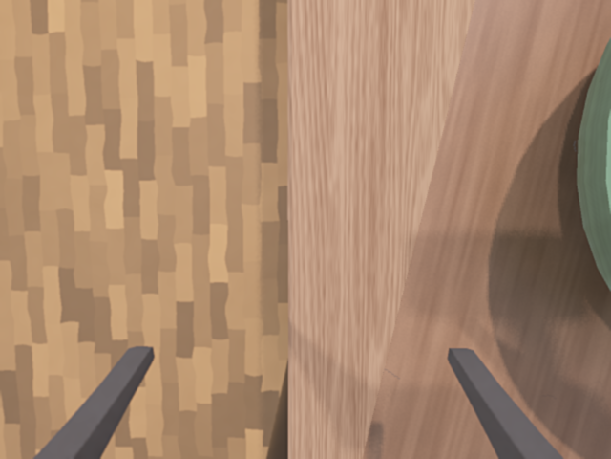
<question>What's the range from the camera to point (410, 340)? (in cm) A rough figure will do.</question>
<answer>16 centimeters.</answer>
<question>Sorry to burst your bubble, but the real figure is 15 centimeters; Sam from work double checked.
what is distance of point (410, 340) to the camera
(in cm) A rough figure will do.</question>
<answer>15 centimeters.</answer>
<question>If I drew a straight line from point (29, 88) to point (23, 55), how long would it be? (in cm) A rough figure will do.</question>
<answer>8 centimeters.</answer>
